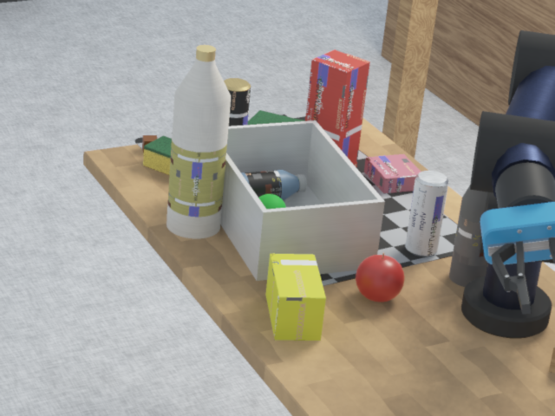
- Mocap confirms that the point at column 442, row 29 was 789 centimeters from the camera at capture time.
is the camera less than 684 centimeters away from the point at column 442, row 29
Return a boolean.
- False
